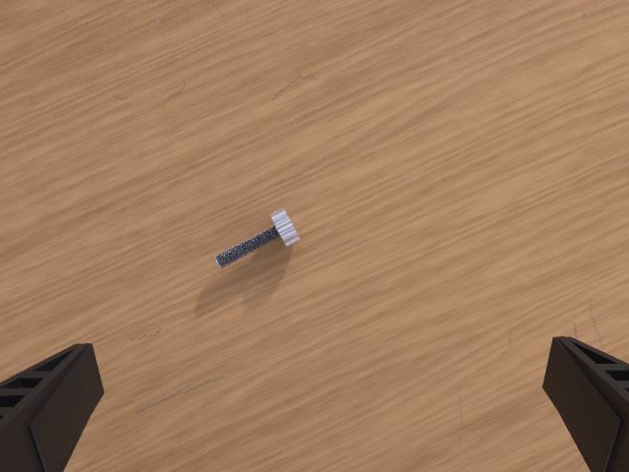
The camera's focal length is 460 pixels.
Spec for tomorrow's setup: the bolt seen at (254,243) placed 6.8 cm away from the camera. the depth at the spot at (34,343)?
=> The spot at (34,343) has a depth from the camera of 15.2 cm.
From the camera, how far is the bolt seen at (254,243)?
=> The bolt seen at (254,243) has a depth from the camera of 14.8 cm.
